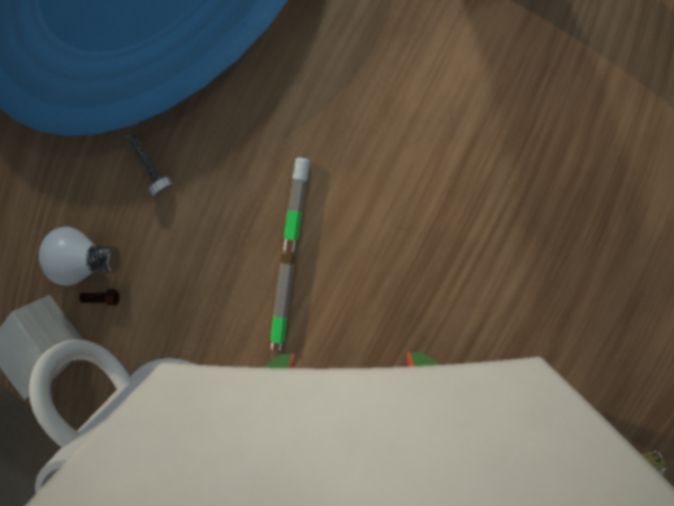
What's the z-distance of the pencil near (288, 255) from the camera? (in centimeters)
20.4
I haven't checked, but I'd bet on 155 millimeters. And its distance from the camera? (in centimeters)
20.4
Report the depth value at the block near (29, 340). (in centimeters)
17.9
